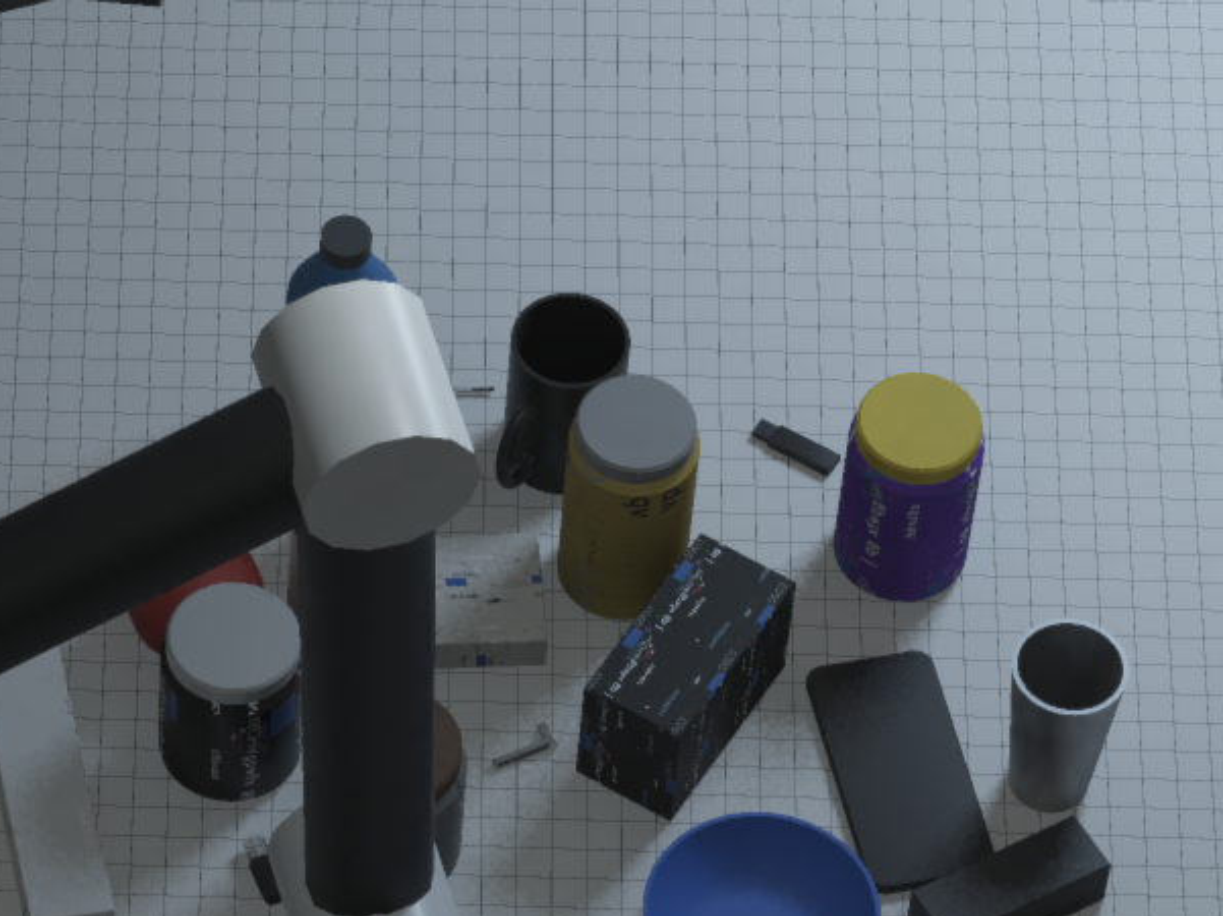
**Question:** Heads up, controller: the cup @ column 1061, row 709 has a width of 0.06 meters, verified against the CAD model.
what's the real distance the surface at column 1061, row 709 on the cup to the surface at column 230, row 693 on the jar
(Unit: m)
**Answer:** 0.48

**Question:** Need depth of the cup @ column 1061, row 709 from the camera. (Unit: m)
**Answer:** 4.3

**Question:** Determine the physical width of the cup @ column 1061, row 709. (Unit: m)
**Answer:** 0.06

